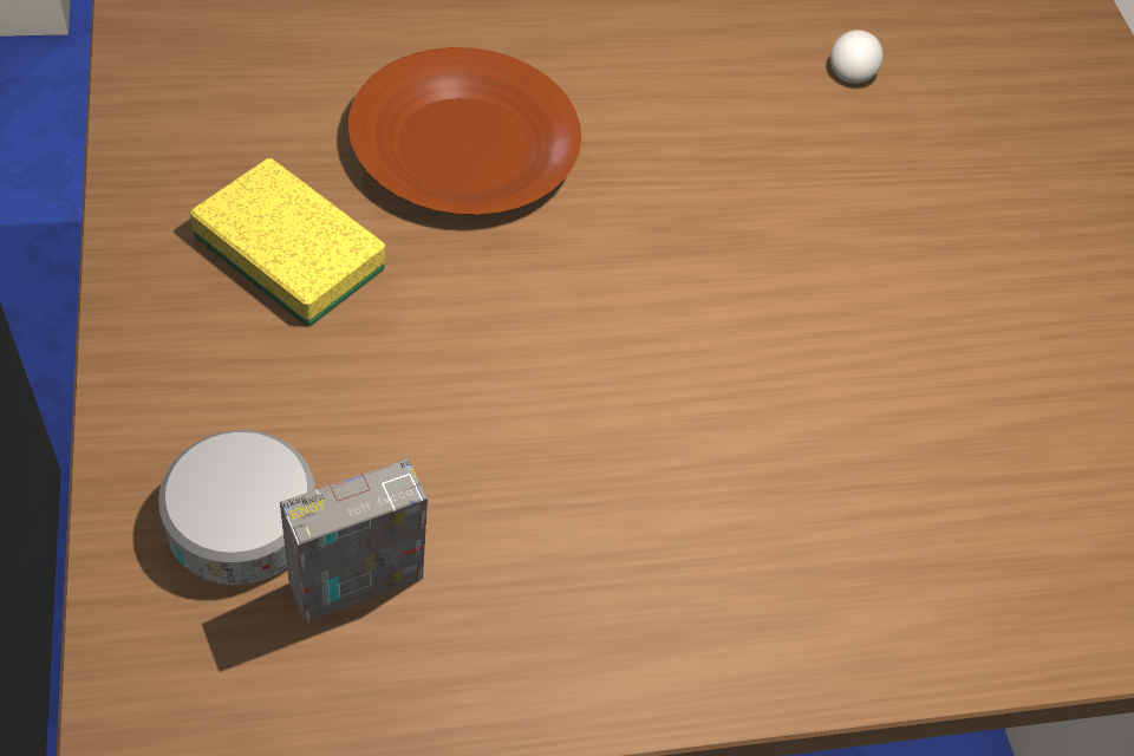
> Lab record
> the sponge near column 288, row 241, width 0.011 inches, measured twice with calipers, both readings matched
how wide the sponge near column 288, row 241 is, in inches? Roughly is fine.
0.011 inches can't be right. It looks like about 3 inches.

